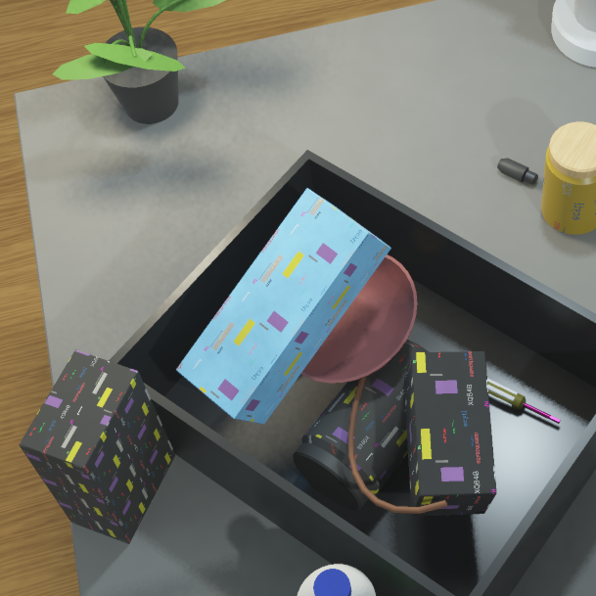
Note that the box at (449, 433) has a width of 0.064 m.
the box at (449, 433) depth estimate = 0.98 m
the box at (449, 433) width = 0.064 m
